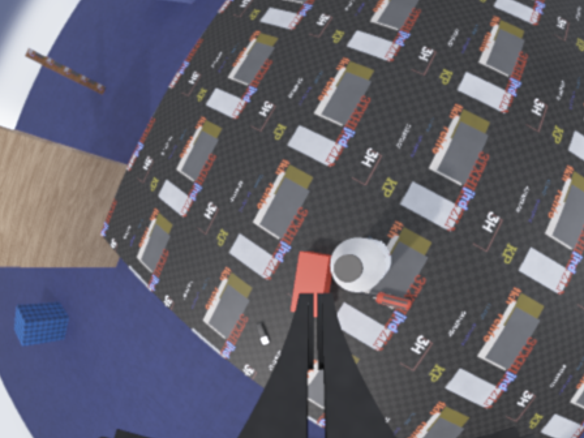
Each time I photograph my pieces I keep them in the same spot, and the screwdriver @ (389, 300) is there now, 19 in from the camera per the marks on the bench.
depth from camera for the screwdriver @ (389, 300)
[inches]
19 in
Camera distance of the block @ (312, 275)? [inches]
20 in
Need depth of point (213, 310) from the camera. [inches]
24.3 in
